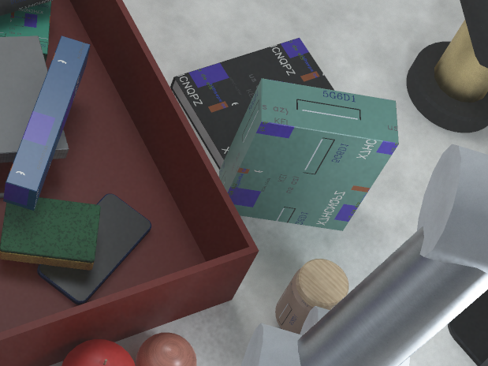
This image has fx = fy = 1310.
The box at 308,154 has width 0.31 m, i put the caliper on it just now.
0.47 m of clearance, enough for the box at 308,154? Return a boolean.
True
